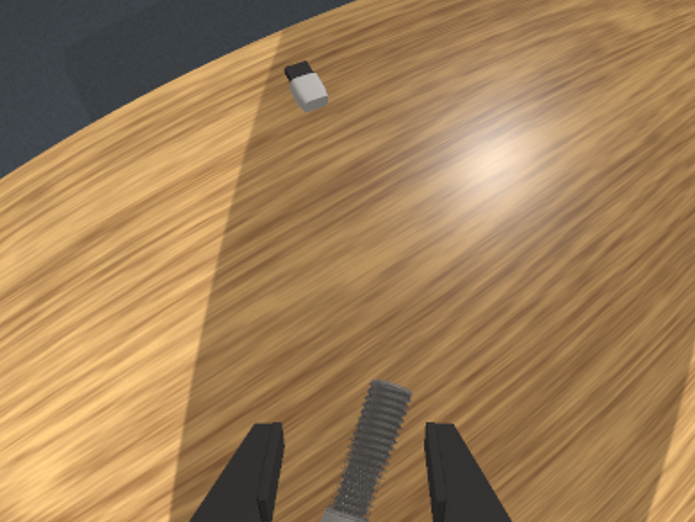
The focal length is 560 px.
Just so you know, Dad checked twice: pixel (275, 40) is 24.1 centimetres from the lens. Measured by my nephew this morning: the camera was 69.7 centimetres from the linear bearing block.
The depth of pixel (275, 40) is 24.1 centimetres.
